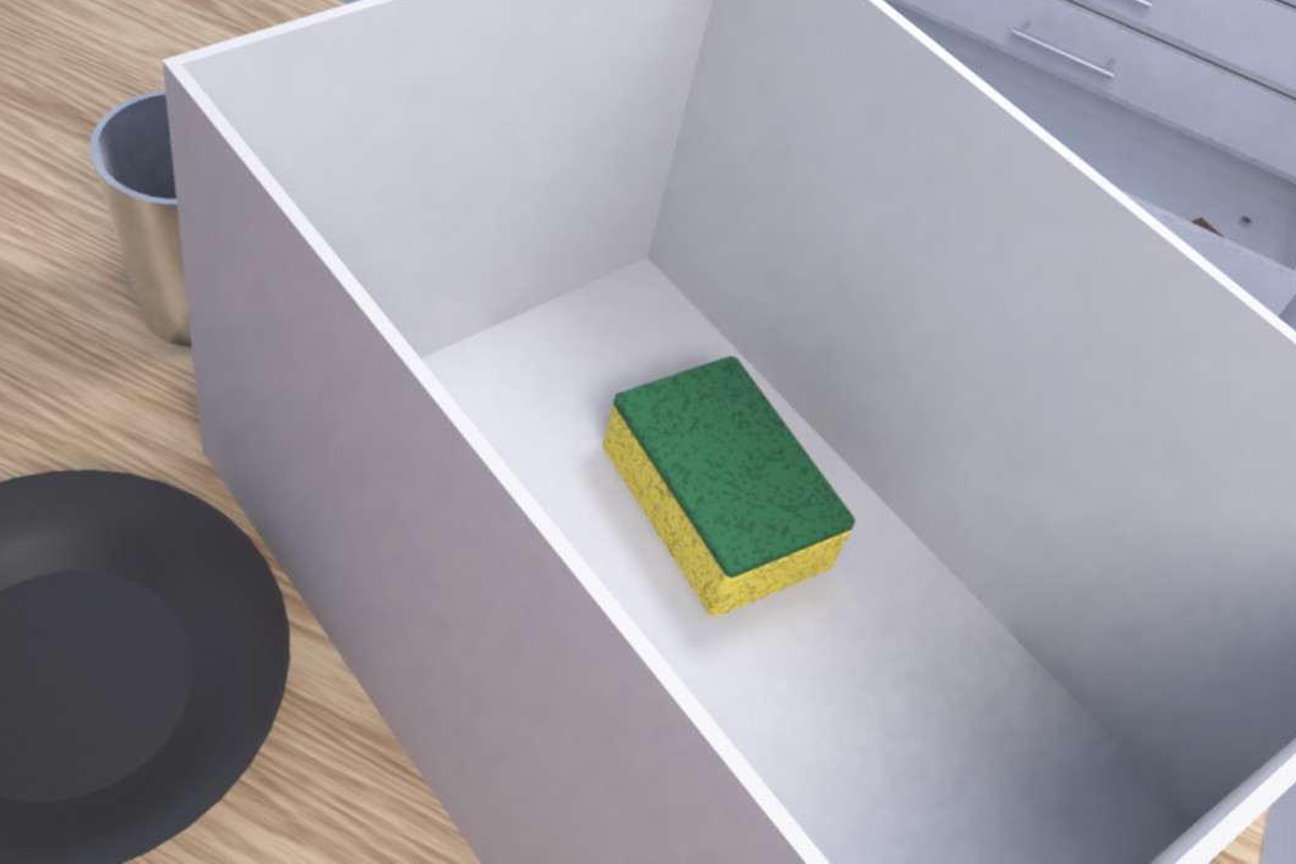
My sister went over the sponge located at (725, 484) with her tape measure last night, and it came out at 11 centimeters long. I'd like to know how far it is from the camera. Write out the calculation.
Real size = 11.0 cm (your figure)
Edges: (662, 379), (793, 585)
Size in pixels = √((793 - 662)² + (585 - 379)²) = 244 px
Focal length ≈ 1420 px
Distance = focal length · real size / size in pixels = 1420 · 11.0 / 244 = 64.0 cm
